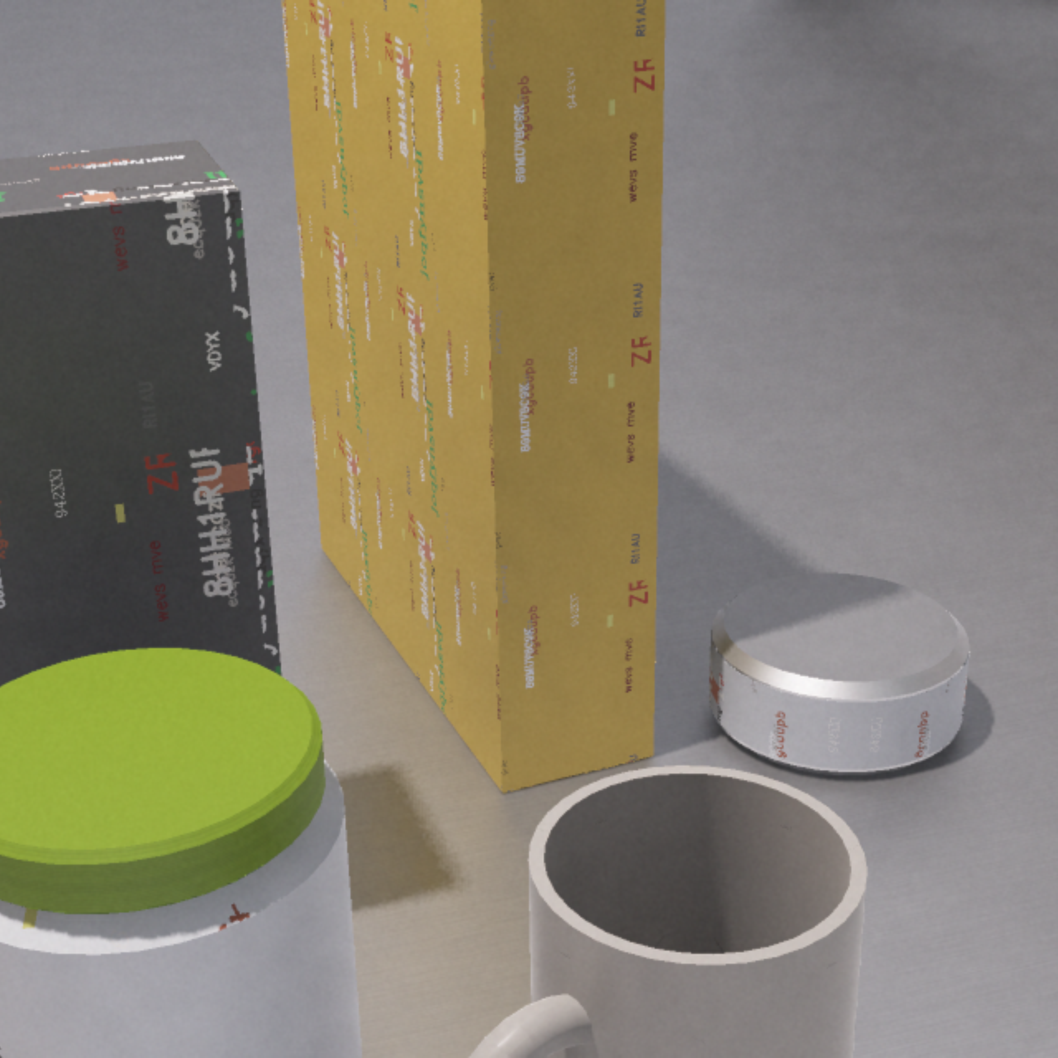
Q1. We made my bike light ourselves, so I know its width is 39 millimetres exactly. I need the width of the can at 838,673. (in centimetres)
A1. About 8.2 centimeters across.

